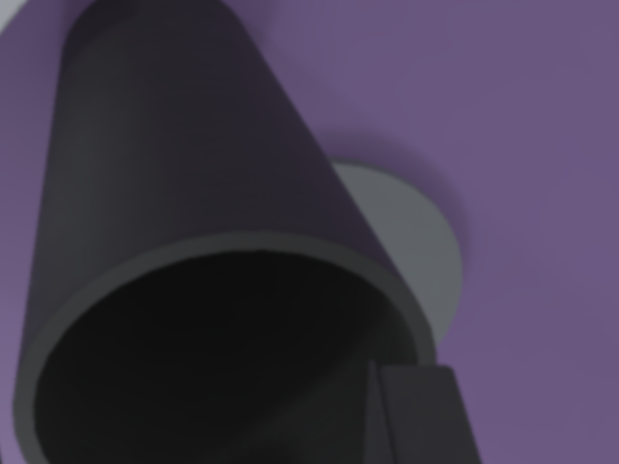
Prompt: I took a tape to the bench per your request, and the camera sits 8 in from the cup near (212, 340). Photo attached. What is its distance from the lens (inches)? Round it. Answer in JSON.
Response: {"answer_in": 8}

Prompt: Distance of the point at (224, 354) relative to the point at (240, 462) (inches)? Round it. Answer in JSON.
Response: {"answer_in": 1}

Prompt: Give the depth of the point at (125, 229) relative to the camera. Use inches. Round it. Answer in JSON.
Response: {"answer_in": 6}

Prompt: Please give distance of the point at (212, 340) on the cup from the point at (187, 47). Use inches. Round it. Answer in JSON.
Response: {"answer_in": 2}

